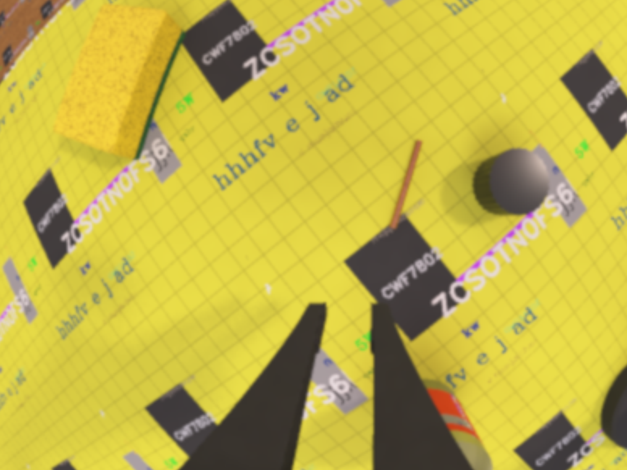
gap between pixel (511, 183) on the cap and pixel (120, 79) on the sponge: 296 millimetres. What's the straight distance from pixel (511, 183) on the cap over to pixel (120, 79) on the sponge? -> Based on your figure, 296 millimetres.
